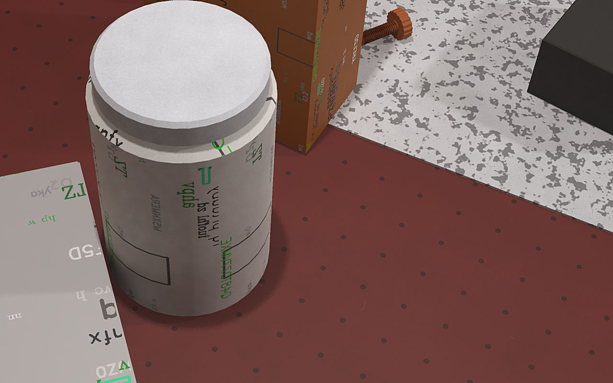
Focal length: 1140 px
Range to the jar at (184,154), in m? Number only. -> 0.479
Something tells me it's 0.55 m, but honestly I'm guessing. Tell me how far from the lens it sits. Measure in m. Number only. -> 0.479
